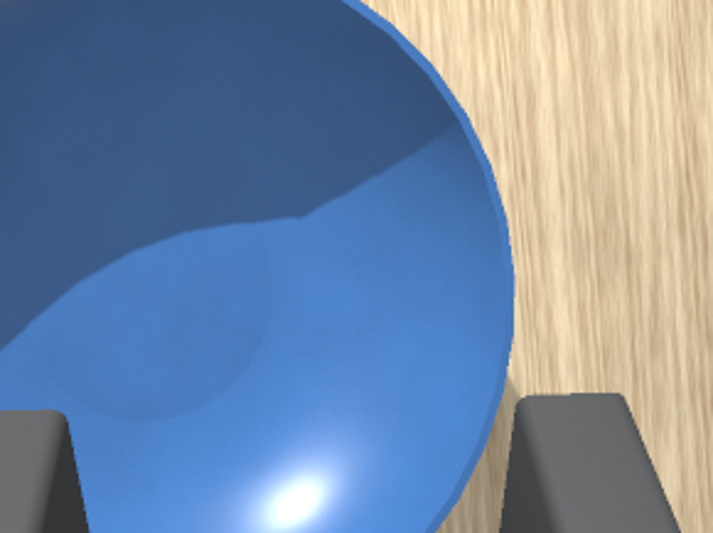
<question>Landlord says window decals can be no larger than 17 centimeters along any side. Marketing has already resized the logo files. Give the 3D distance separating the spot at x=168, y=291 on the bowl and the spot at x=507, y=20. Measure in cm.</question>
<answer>Roughly 15 centimeters.</answer>
